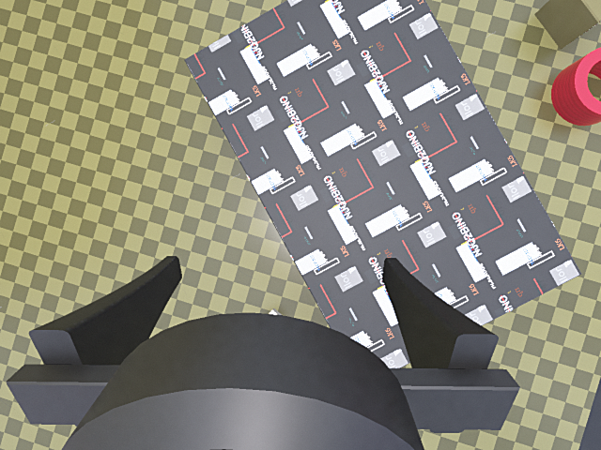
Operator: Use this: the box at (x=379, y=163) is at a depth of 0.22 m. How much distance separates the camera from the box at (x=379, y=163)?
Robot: It's 0.22 m.
